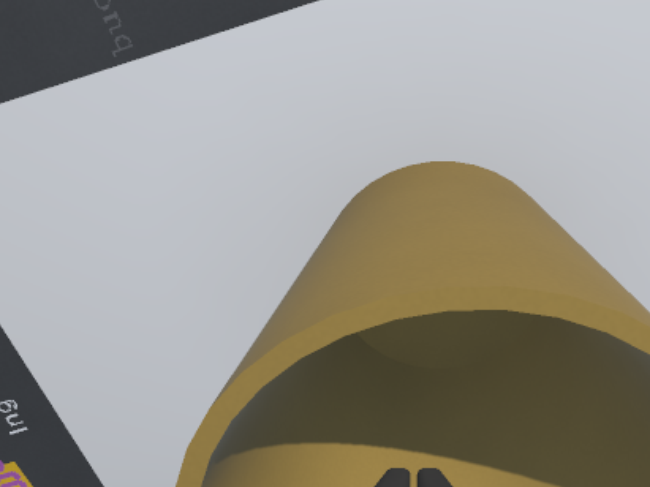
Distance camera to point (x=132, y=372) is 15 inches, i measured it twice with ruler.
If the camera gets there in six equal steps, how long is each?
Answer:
2.5 inches
